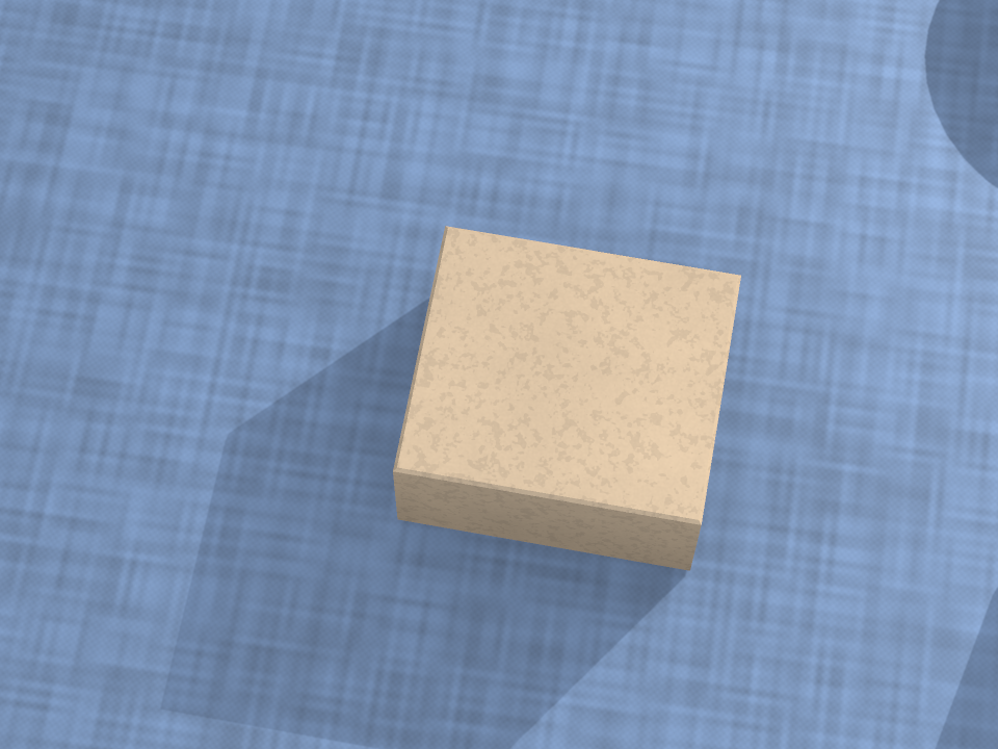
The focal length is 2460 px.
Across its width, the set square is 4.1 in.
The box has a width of 2.7 in.
